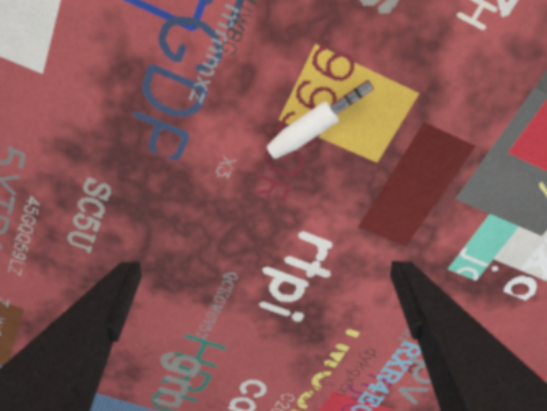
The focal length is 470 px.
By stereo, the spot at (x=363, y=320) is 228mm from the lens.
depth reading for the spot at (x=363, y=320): 228mm
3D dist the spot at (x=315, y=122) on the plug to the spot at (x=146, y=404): 181mm
